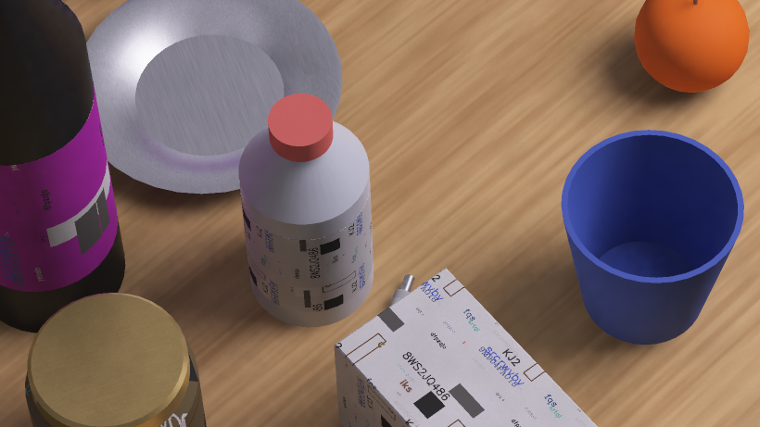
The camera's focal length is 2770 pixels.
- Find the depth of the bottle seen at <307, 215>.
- about 130 cm
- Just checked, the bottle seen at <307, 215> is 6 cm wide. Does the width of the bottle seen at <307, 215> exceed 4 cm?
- yes
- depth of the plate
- about 144 cm
